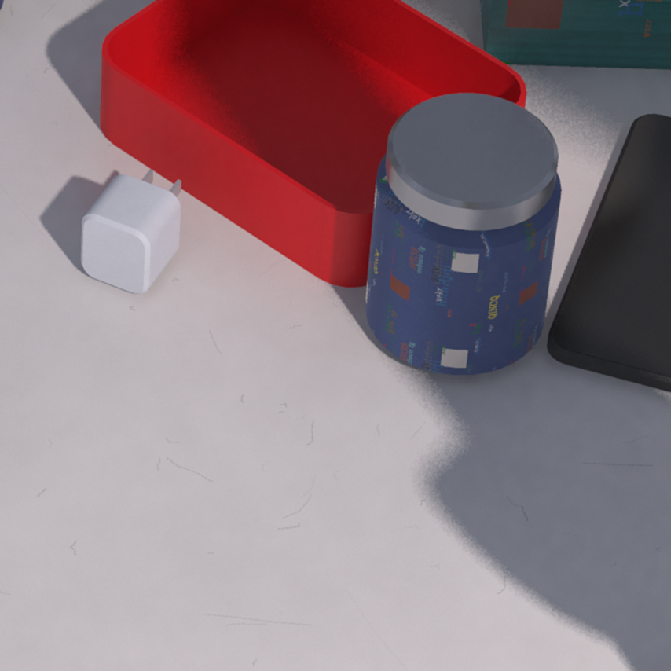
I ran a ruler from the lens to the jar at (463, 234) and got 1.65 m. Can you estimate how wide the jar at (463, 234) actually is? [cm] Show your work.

Distance ≈ 165.0 cm, as given
Edge pixels: (372, 224), (554, 243)
Apparent size = sqrt((554 - 372)^2 + (243 - 224)^2) = 183 px
Focal length ≈ 4190 px
Actual size = distance * apparent size / focal length = 165.0 * 183 / 4190 = 7.2 cm
